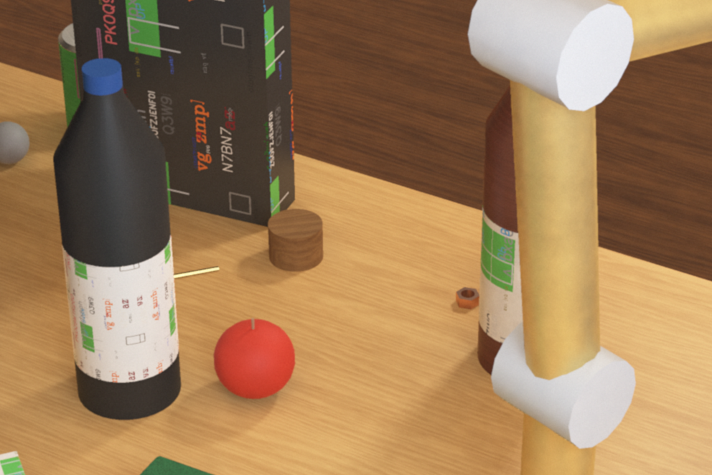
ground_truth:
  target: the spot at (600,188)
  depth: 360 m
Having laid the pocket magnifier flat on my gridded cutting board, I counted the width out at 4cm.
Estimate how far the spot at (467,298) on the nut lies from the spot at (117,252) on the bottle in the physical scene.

~37cm

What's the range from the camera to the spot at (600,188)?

Roughly 365cm. The 360 m figure must have the wrong number or unit.

